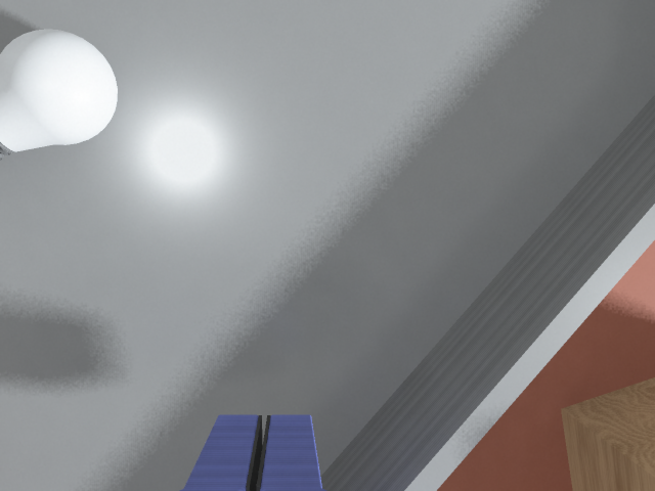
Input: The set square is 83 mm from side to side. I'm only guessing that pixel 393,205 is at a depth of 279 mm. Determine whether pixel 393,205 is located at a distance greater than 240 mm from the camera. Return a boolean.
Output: false
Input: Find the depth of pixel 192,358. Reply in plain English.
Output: Along the camera's viewing axis, pixel 192,358 is 130 mm out.
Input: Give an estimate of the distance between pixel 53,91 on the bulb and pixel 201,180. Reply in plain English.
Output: The Euclidean distance from pixel 53,91 on the bulb to pixel 201,180 measures 36 mm.
